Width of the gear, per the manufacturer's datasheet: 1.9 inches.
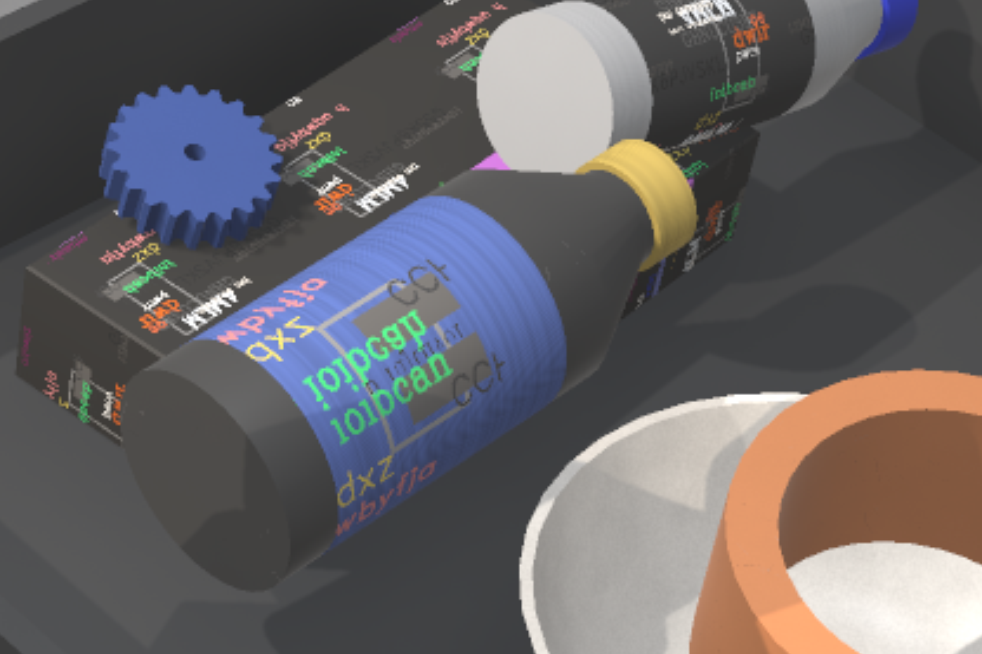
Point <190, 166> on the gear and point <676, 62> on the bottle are 5.3 inches apart.
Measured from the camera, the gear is 39.9 inches away.
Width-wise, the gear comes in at 1.9 inches.
